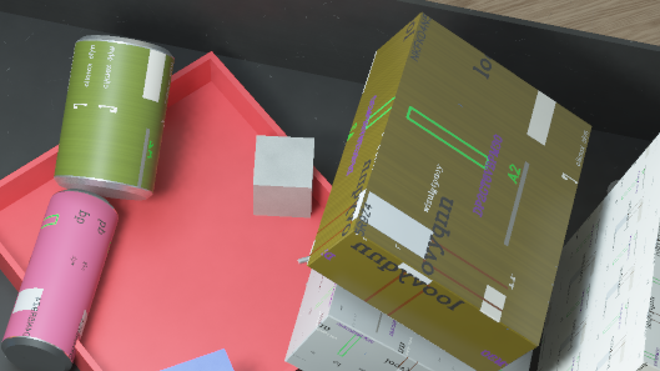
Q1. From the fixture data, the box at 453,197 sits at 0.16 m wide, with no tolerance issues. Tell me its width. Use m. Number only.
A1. 0.16

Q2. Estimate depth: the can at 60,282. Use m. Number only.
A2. 1.6

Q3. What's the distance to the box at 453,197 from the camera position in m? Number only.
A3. 1.48

